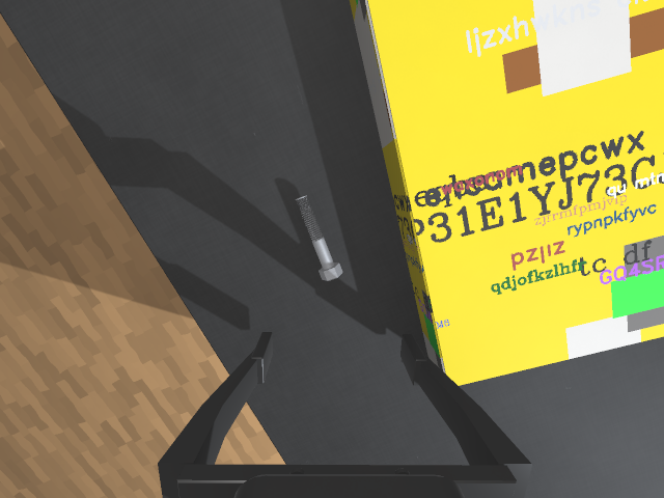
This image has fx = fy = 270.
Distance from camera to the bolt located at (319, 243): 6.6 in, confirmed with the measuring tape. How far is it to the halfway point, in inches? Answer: 3.3 in
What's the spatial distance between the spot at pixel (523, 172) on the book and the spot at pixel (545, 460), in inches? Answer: 9.1 in
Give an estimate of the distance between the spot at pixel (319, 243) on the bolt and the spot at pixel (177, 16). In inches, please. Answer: 5.8 in
